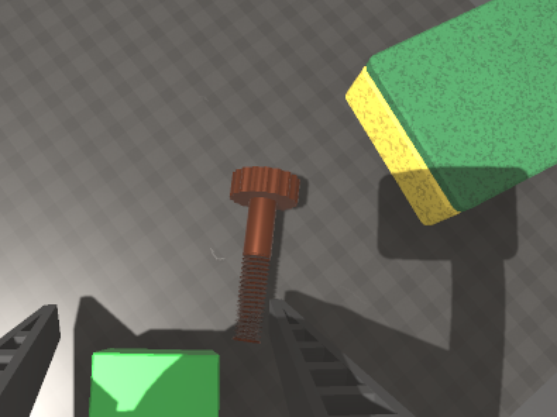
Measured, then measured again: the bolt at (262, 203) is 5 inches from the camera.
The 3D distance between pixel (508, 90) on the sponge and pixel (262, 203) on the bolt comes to 3 inches.
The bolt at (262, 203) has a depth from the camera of 5 inches.
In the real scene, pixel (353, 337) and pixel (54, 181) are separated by 4 inches, point to point.
